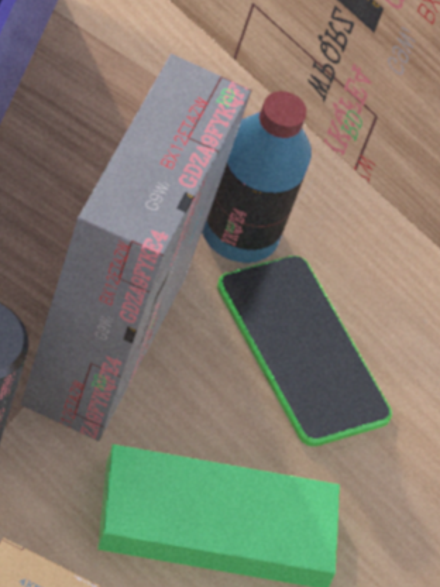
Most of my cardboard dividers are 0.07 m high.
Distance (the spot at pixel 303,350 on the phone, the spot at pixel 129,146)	0.26 m.
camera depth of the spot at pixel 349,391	2.44 m.
